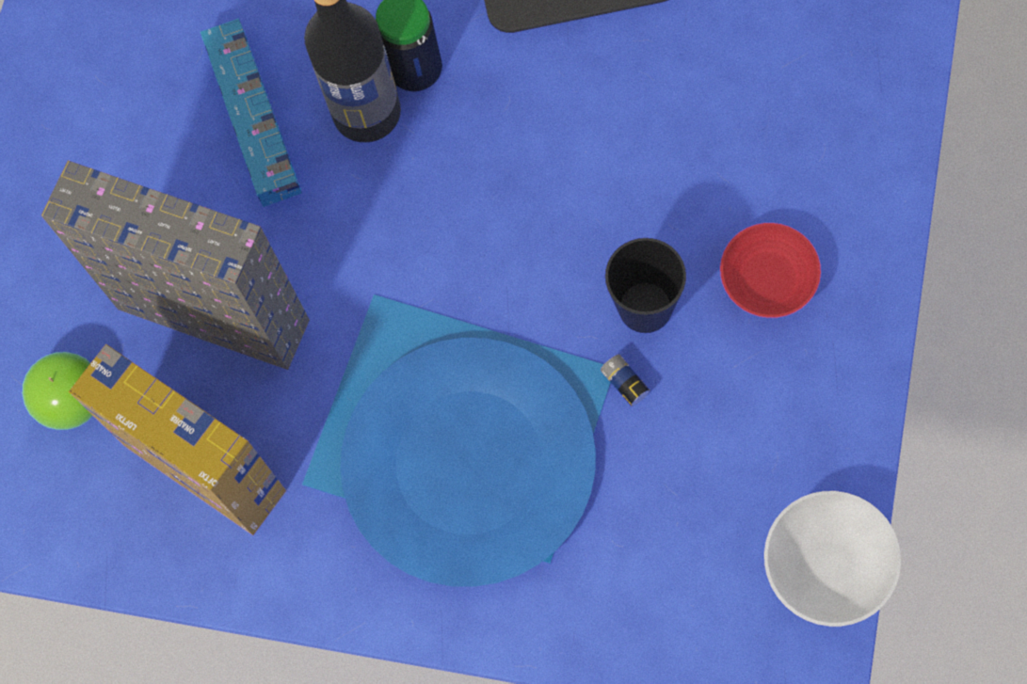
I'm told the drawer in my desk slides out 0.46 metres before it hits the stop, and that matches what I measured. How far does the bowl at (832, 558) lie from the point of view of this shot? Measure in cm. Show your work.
Actual span ≈ 13.4 cm
Endpoints: (764, 558), (900, 558)
Span in the image = 900 − 764 = 136 px
Focal length ≈ 1970 px
Distance = focal length × actual span / span in the image = 1970 × 13.4 / 136 = 194.1 cm
